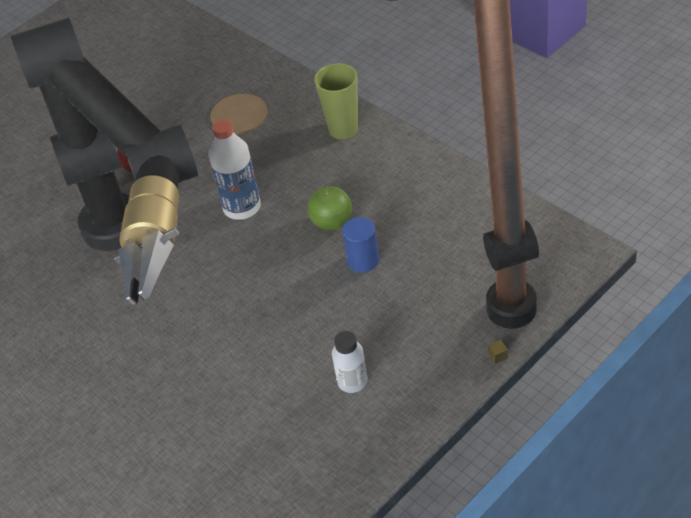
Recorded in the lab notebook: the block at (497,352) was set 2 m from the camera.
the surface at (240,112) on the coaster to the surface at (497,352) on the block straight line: 0.8 m
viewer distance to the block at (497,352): 2 m
